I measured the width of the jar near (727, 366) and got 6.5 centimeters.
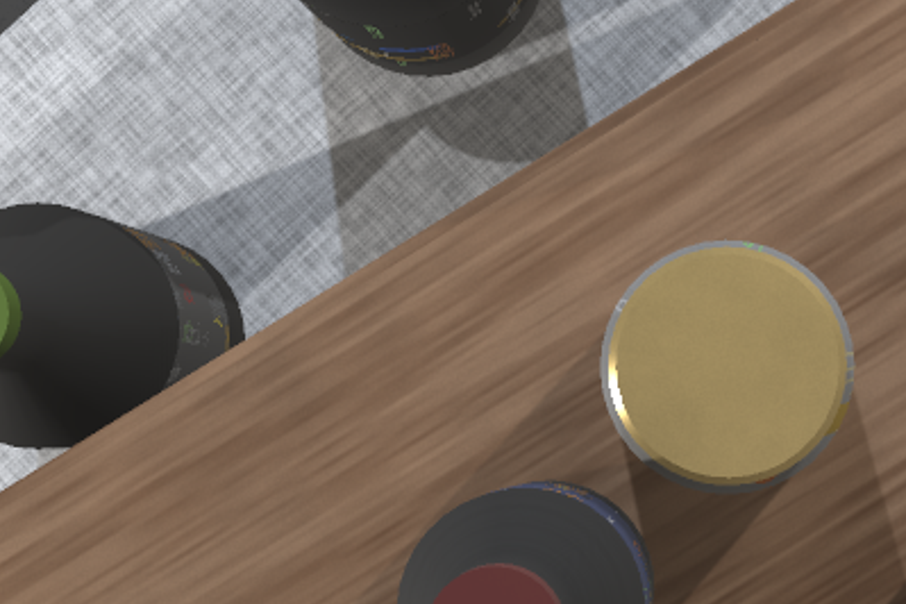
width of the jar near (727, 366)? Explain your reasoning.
Physical size = 6.5 cm (from the question)
Answer: 6.5 cm
